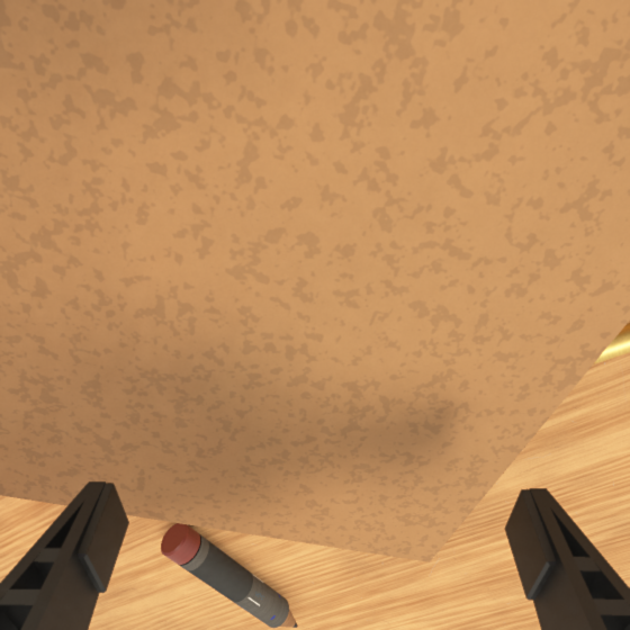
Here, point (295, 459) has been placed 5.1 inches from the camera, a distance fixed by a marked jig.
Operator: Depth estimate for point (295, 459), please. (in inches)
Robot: 5.1
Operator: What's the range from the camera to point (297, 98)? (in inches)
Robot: 3
